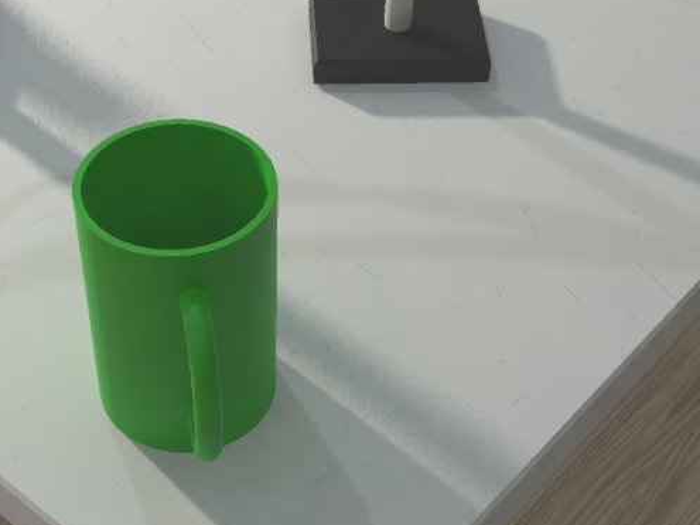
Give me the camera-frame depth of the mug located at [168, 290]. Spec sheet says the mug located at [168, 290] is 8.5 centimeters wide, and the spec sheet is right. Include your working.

Physical span ≈ 8.5 cm (given)
Opposite edges: (85, 290), (276, 290)
Span in pixels = 276 − 85 = 191 px
Focal length ≈ 1370 px
Distance = focal length × physical span ÷ span in pixels = 1370 × 8.5 ÷ 191 = 61.0 cm
